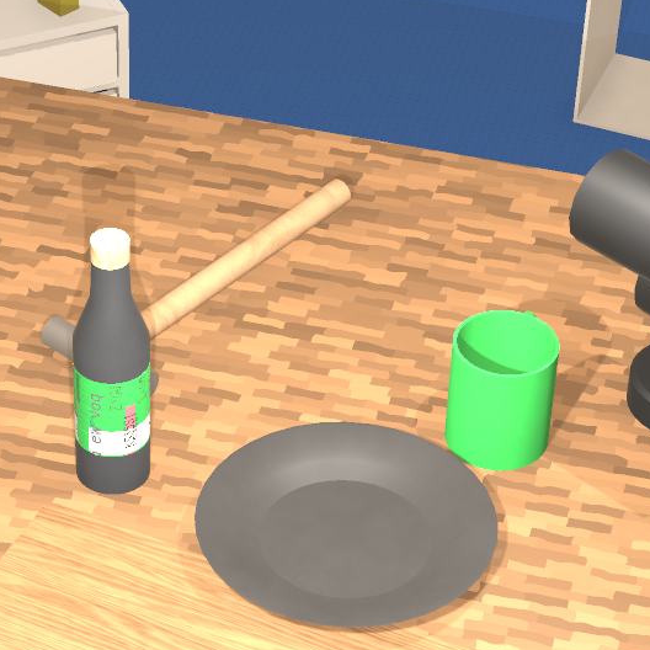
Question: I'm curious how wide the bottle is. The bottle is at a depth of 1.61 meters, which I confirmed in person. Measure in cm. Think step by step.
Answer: Distance from the camera = 161.0 cm (as stated)
Endpoints: (73, 361), (149, 361)
Apparent size = 149 - 73 = 76 px
Focal length: about 2860 px
True size = distance from the camera * apparent size / focal length = 161.0 * 76 / 2860 = 4.3 cm
